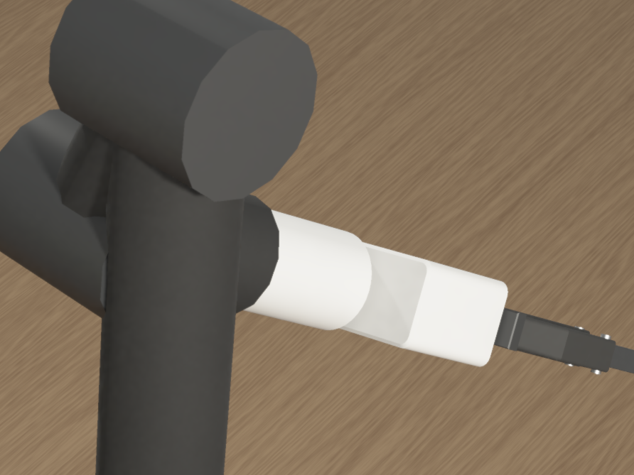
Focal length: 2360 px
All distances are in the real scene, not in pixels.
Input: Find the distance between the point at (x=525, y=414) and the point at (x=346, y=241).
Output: 158.8 centimeters
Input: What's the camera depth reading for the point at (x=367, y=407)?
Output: 254.3 centimeters
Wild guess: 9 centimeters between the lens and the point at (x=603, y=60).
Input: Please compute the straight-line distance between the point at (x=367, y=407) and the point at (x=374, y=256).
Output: 158.6 centimeters
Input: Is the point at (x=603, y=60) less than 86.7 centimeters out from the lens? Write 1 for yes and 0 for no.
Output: 0
